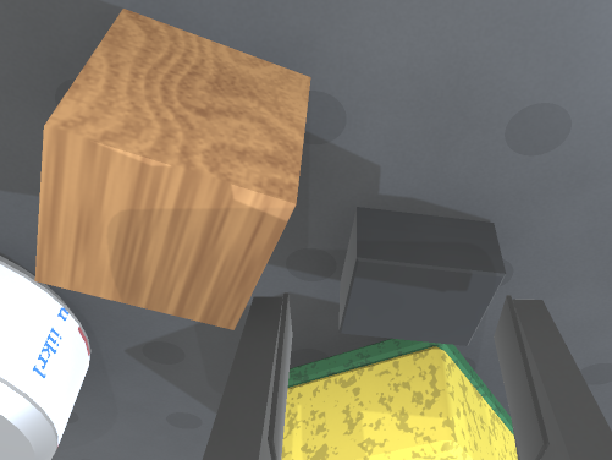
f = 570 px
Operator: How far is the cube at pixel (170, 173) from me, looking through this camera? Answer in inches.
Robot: ~3 in
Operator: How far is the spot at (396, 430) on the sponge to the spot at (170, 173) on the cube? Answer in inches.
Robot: ~4 in
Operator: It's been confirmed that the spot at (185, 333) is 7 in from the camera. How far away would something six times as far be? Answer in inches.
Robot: 42 in
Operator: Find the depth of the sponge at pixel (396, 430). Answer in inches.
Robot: ~6 in
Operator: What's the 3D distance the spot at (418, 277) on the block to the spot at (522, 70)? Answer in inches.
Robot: ~2 in
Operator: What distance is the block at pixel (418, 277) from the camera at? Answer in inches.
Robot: ~5 in
